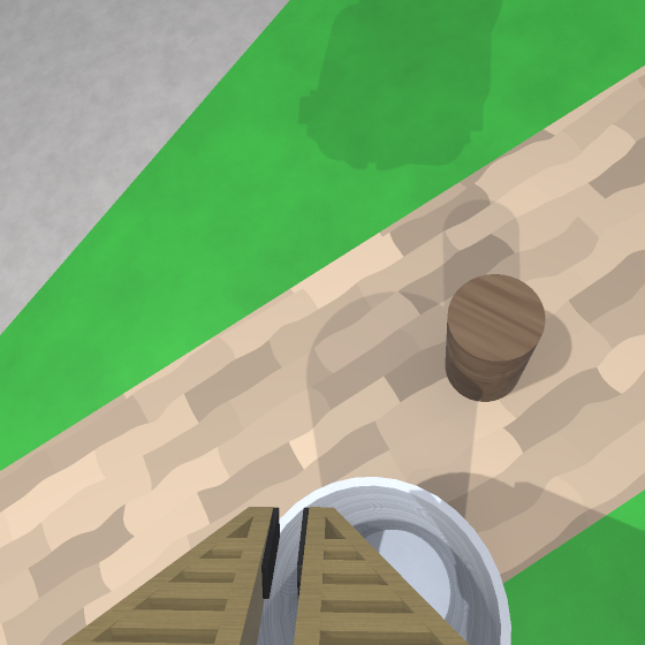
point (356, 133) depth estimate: 15 inches
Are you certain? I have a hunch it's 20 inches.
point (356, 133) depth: 15 inches
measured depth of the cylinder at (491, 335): 9 inches
